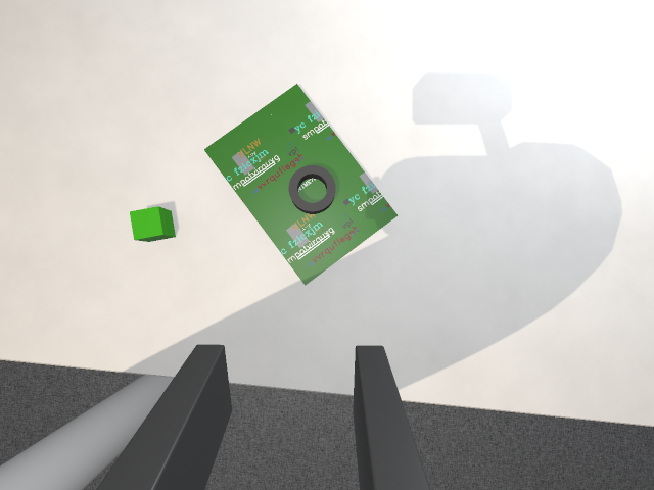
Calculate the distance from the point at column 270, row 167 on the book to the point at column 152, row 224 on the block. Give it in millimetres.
139 millimetres
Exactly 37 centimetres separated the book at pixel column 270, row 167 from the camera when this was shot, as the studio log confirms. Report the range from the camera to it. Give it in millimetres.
370 millimetres
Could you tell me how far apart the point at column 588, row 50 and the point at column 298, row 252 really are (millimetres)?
431 millimetres
